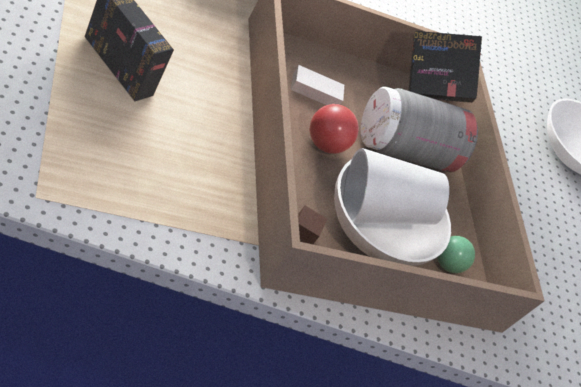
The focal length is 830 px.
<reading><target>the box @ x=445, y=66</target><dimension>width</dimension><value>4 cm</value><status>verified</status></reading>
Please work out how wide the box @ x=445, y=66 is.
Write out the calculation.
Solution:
Physical size = 4.0 cm (as stated)
There's nothing to calculate: the width is 4.0 cm.
